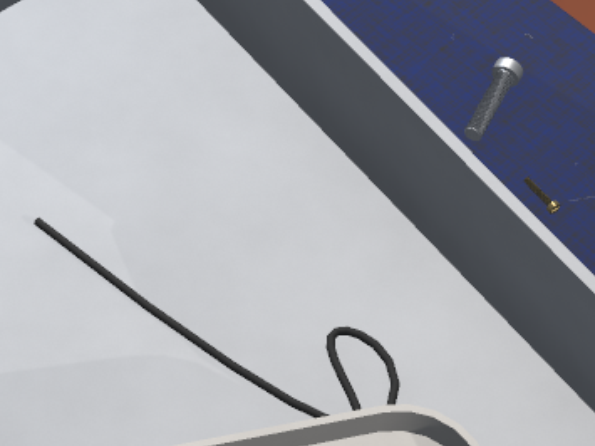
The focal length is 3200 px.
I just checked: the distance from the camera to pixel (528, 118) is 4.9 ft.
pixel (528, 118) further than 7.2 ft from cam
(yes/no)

No.

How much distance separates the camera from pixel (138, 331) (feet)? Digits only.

4.7

